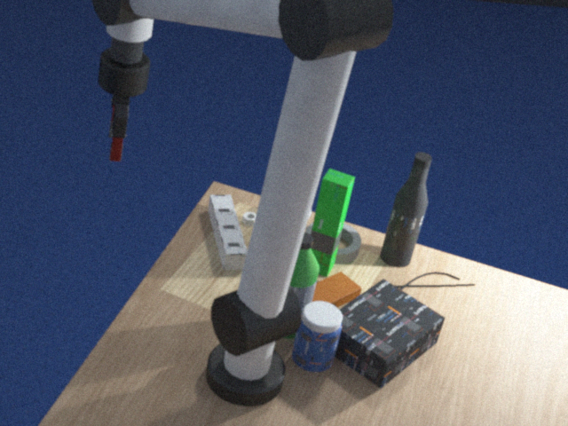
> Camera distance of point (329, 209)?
176 cm
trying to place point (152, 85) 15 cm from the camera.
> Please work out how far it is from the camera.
398 cm
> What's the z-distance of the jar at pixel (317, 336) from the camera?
158 cm
